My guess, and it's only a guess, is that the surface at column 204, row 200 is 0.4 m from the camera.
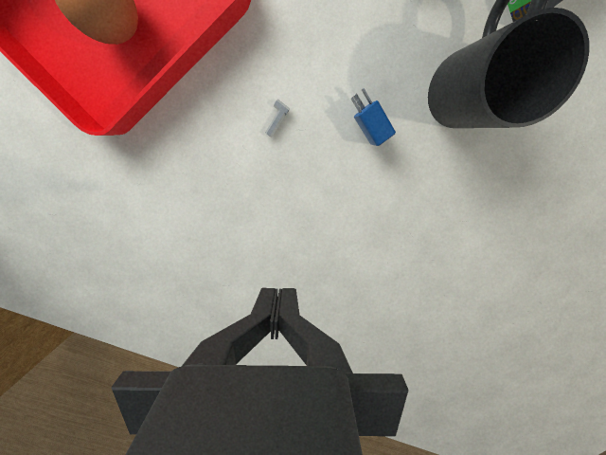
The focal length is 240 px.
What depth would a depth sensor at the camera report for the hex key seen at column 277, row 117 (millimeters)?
257

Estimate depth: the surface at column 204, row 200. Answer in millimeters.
300

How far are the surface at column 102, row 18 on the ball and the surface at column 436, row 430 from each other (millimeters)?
780

